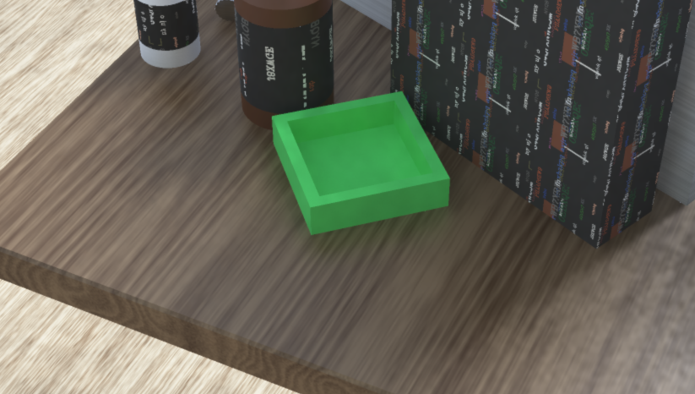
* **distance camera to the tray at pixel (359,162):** 85.2 centimetres
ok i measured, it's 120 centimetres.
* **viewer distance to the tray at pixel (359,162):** 120 centimetres
